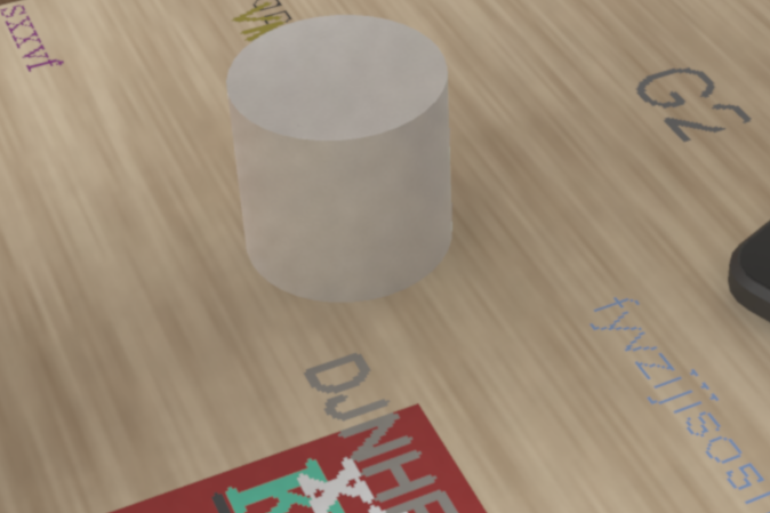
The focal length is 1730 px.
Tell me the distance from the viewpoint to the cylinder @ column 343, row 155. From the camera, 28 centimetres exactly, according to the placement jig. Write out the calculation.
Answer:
Distance: about 28.0 cm, as given
There's nothing to calculate: the depth is 28.0 cm.
